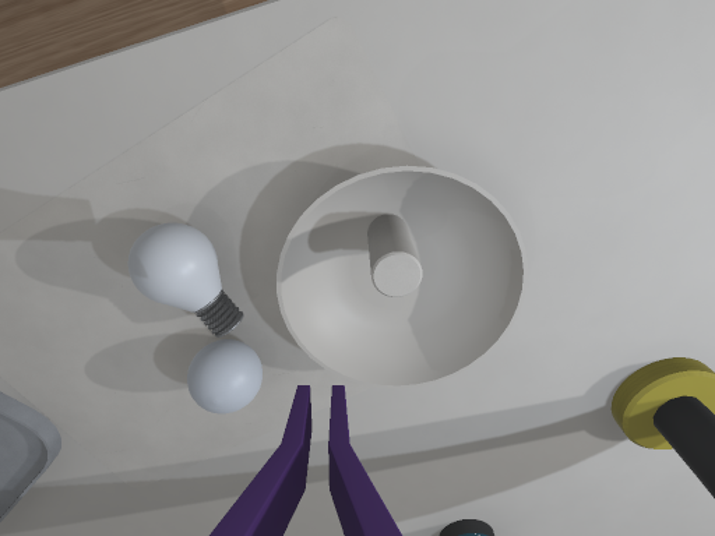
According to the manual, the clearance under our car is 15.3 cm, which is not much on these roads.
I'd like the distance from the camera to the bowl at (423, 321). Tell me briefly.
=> The depth of the bowl at (423, 321) is 32.9 cm.
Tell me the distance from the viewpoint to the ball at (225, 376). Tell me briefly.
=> Measured from the camera, the ball at (225, 376) is 29.7 cm away.
